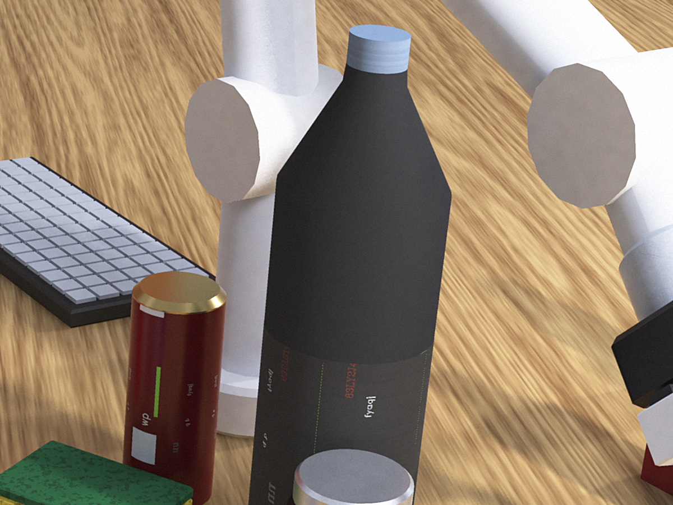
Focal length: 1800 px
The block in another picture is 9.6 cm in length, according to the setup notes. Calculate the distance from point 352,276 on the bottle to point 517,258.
A string stretched from point 352,276 on the bottle to point 517,258 would measure 61.6 cm.

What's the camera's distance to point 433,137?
The camera is separated from point 433,137 by 174.9 cm.

